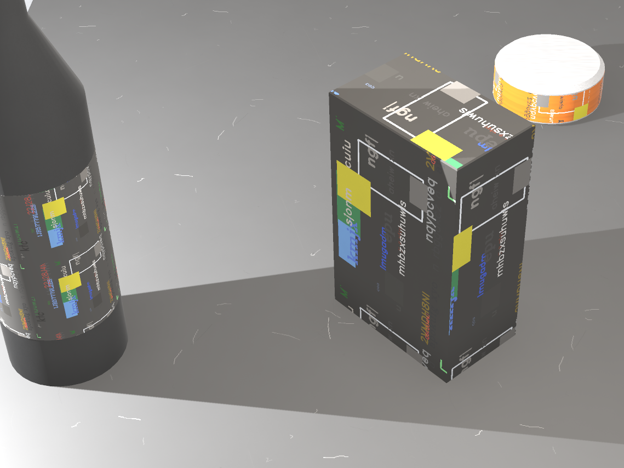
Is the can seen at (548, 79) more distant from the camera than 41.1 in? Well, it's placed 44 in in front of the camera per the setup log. Yes.
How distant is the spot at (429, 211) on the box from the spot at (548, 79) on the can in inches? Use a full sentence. The Euclidean distance from the spot at (548, 79) on the can to the spot at (429, 211) on the box measures 13.8 in.
